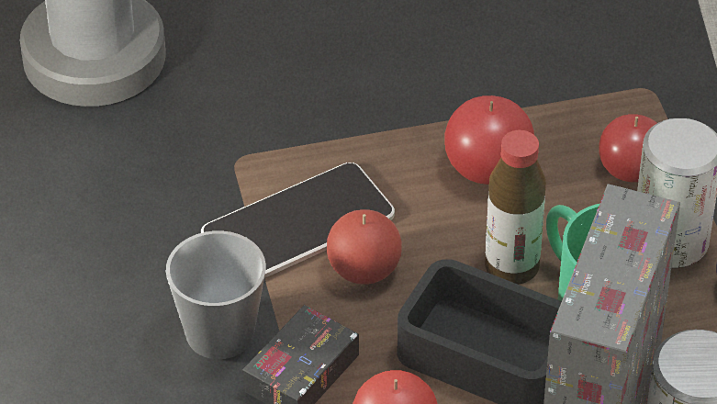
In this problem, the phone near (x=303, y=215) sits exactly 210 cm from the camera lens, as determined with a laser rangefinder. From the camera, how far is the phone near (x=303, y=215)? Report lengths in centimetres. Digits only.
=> 210
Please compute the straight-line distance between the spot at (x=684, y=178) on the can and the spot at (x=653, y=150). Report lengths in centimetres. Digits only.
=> 4
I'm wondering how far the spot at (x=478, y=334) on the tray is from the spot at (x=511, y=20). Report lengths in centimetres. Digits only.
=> 39
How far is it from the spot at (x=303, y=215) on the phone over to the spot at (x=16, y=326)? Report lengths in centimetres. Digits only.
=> 26
